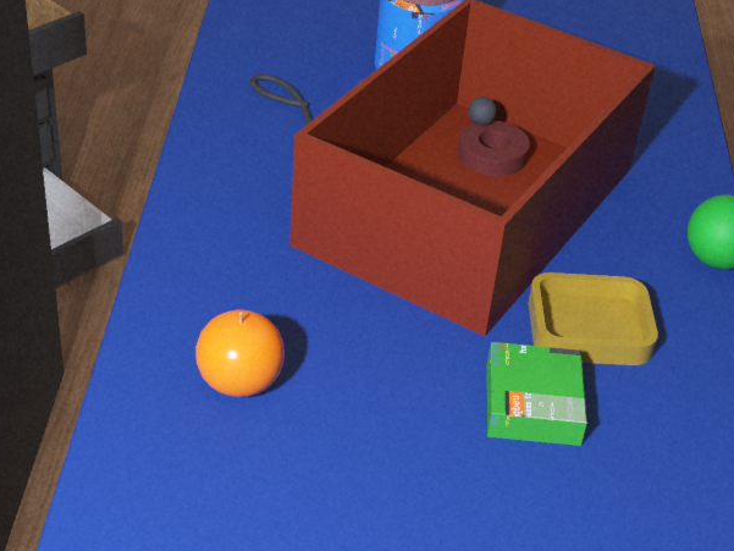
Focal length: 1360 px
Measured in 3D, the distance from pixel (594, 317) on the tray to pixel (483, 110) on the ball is 0.266 m.
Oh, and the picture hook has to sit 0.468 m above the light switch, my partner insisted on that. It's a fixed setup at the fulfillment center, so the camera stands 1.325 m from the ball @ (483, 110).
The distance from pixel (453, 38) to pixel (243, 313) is 0.421 m.
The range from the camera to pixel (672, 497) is 1.021 m.
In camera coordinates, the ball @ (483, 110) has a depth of 1.325 m.
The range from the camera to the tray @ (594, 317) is 1.167 m.
